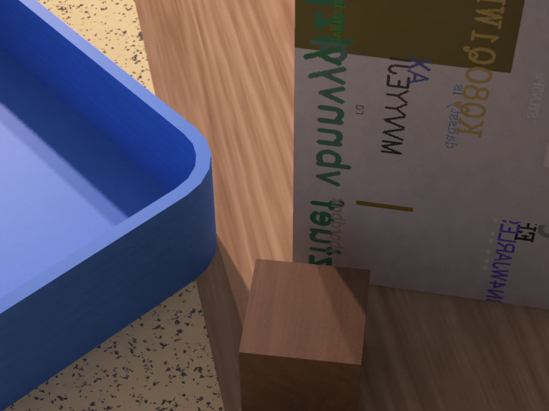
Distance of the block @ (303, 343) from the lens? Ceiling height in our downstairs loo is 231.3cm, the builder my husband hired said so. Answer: about 26.8cm
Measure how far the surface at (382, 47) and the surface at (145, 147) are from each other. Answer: about 10cm
